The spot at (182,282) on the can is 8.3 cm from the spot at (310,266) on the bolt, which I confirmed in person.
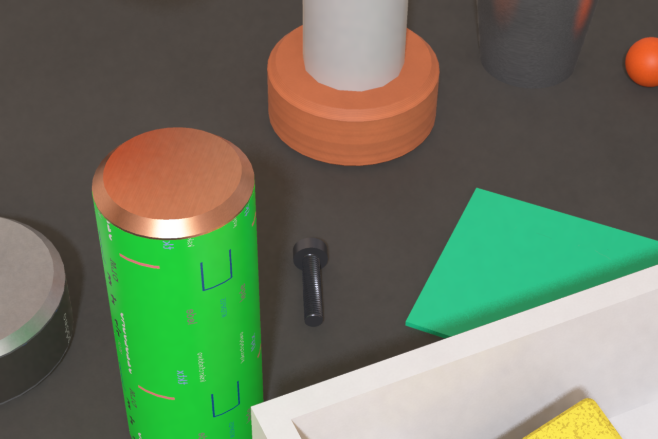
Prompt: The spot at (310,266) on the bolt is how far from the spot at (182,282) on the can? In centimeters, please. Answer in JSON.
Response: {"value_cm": 8.3}

